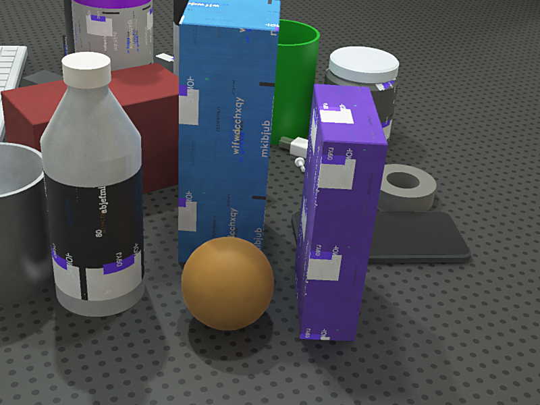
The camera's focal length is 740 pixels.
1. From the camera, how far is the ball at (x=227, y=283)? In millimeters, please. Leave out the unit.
497
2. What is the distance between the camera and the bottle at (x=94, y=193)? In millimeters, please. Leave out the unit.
485
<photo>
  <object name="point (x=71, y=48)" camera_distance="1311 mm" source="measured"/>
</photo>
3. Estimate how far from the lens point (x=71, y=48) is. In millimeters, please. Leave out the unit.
1311
